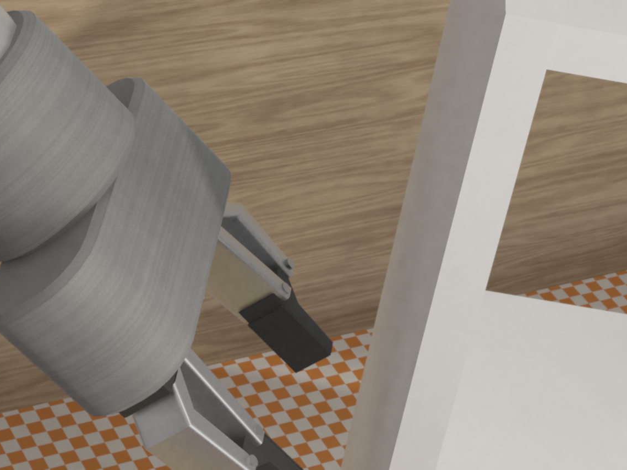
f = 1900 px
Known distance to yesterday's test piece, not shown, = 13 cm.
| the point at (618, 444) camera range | 72.4 cm |
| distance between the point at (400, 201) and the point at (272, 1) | 18.7 cm |
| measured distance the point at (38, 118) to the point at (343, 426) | 46.4 cm |
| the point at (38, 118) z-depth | 62 cm |
